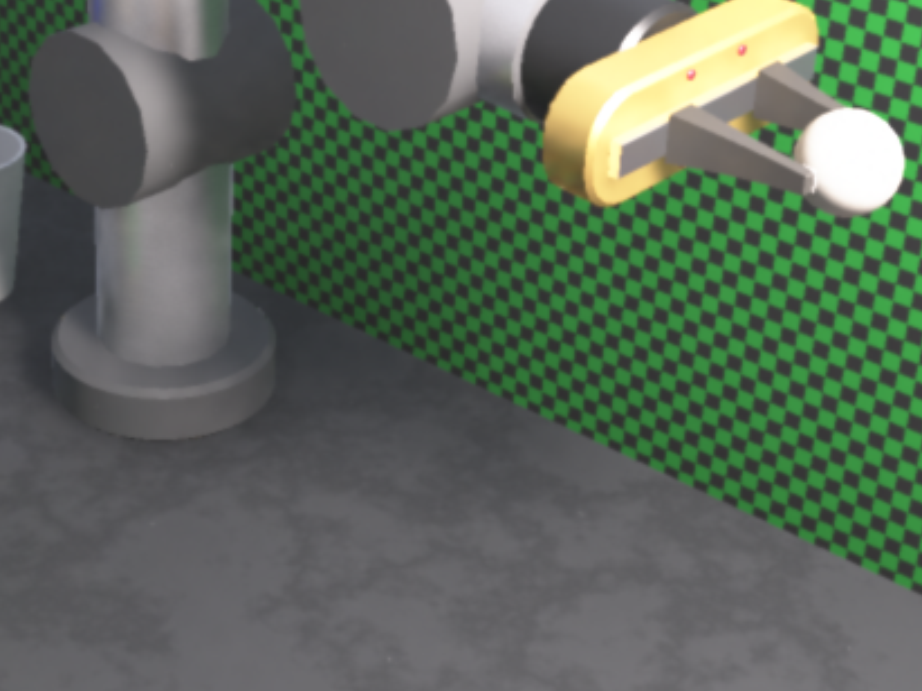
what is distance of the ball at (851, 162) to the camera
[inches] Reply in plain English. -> The ball at (851, 162) has a depth from the camera of 31.5 in.
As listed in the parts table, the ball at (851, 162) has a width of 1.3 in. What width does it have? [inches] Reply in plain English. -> Edge to edge, the ball at (851, 162) spans 1.3 in.
